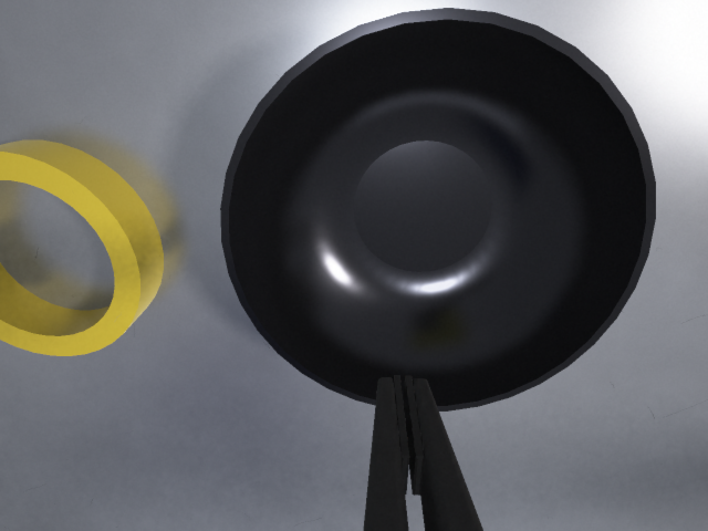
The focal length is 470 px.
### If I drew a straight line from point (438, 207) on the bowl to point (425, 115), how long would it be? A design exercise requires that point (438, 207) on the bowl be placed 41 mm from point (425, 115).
Looks like 39 mm.

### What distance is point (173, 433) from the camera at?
Looks like 280 mm.

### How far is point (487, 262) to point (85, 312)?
Straight line: 203 mm.

